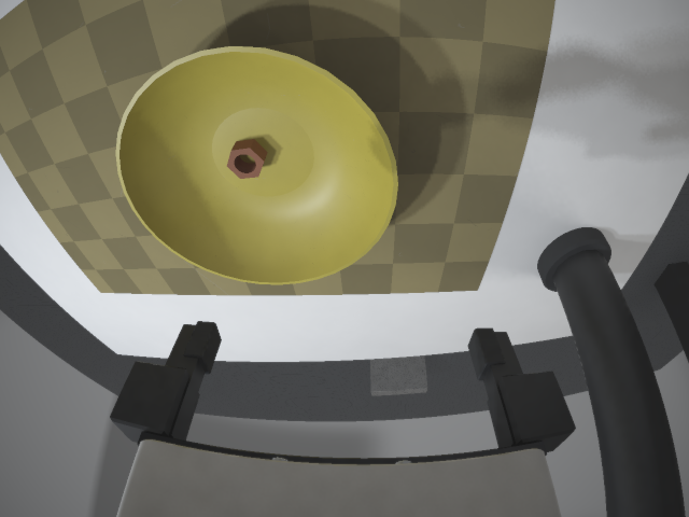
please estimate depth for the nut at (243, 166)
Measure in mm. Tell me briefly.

Close to 244 mm.

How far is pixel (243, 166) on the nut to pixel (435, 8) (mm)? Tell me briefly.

Straight line: 175 mm.

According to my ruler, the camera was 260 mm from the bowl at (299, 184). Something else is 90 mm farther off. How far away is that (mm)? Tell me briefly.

Going by the figure you gave, it's 350 mm.

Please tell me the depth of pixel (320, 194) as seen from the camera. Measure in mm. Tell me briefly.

263 mm from the camera.

